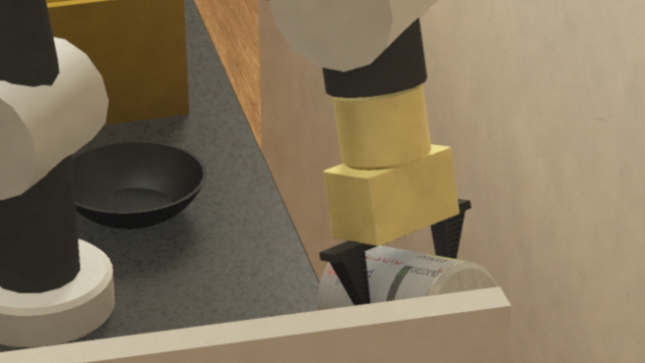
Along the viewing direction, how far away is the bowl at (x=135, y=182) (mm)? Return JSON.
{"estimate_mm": 1695}
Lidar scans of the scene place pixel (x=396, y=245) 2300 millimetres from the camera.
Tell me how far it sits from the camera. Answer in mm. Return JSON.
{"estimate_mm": 2300}
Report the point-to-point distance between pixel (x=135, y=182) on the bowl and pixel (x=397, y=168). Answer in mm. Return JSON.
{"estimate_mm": 424}
